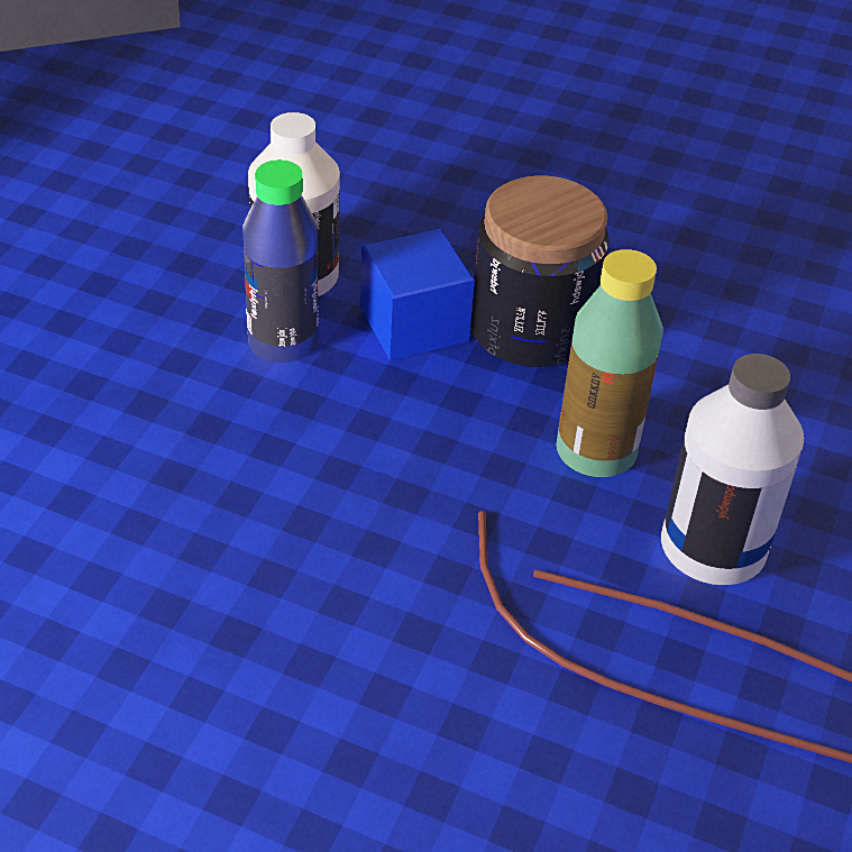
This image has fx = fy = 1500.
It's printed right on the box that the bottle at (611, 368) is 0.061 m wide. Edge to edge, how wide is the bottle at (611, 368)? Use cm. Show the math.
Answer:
Physical span = 6.1 cm (from the question)
There's nothing to calculate: the width is 6.1 cm.
